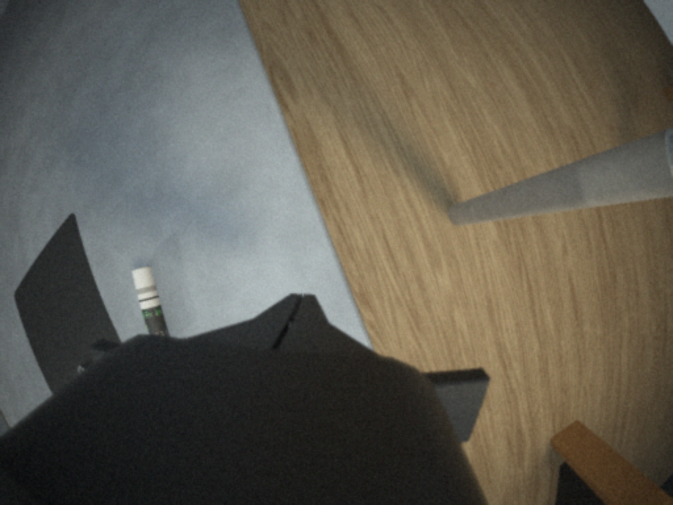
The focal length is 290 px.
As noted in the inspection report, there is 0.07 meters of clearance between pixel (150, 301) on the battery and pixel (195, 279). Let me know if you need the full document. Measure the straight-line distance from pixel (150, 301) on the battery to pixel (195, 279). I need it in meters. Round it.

0.07 meters

